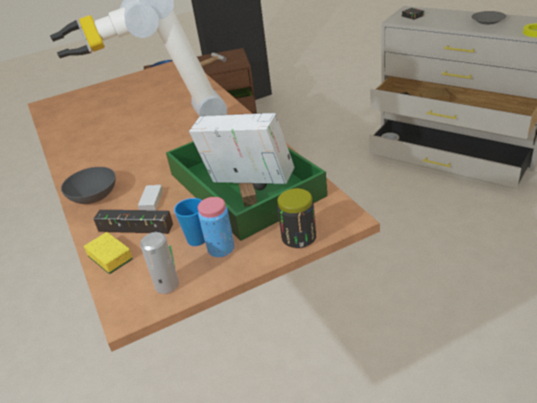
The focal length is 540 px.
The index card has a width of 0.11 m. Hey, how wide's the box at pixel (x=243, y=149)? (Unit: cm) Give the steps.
Depth ~ 132.8 cm
Endpoints: (199, 151), (287, 148)
Apparent span = sqrt((287 - 199)**2 + (151 - 148)**2) = 88 px
True span = depth * apparent span / focal length = 132.8 * 88 / 540 = 21.6 cm
